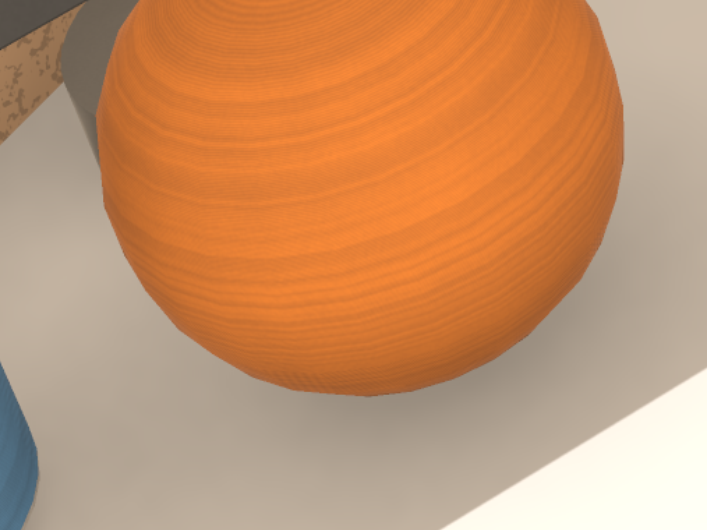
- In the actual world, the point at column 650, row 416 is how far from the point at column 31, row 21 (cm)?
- 17.2 cm
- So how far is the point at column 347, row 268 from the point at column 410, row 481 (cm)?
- 4.5 cm
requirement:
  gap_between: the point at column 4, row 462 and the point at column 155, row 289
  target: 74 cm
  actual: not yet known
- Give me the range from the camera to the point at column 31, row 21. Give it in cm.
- 67.2 cm
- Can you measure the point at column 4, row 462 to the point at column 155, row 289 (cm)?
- 3.8 cm
